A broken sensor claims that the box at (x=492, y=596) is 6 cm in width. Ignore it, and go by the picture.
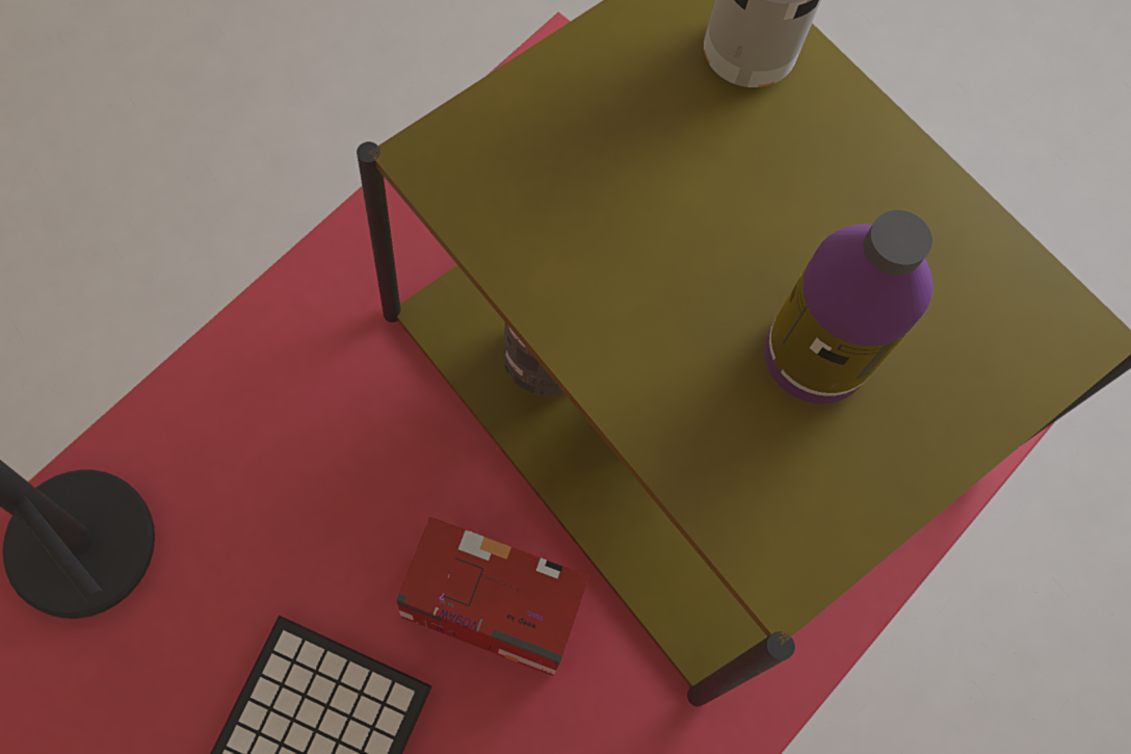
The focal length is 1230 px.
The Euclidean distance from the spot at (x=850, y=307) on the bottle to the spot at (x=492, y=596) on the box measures 37 cm.
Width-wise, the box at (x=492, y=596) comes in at 8 cm.
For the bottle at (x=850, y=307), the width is 6 cm.
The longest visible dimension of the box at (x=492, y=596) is 12 cm.
